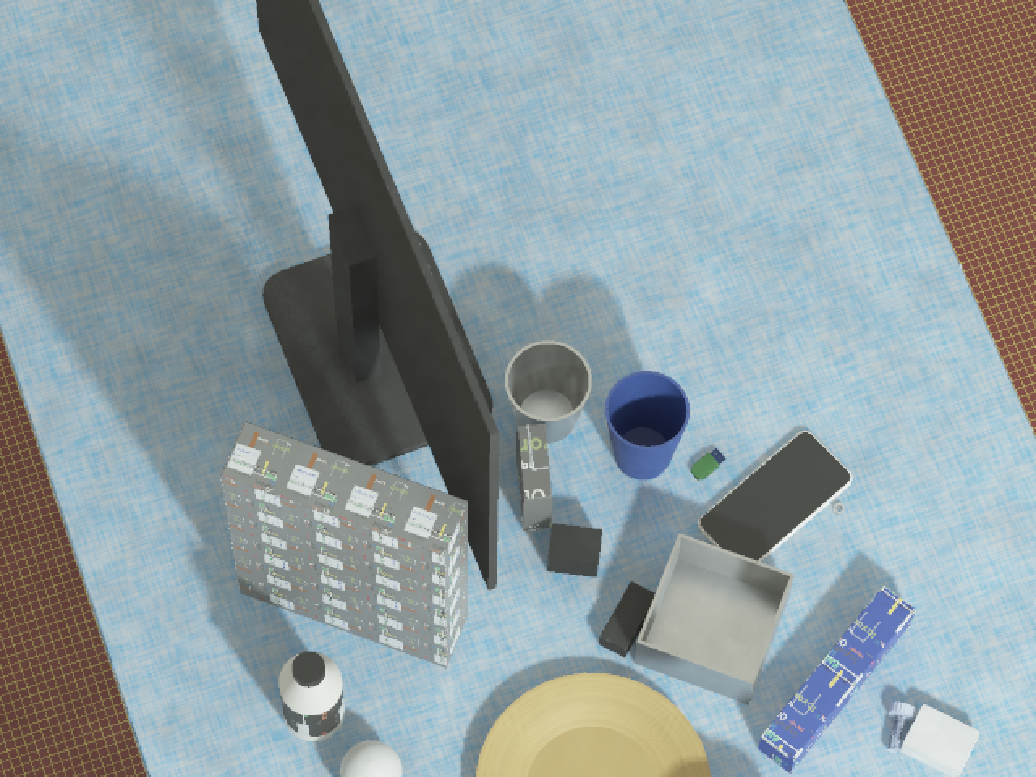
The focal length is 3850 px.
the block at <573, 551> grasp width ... 0.05 meters.
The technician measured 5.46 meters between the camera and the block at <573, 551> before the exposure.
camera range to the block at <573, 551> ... 5.46 meters.
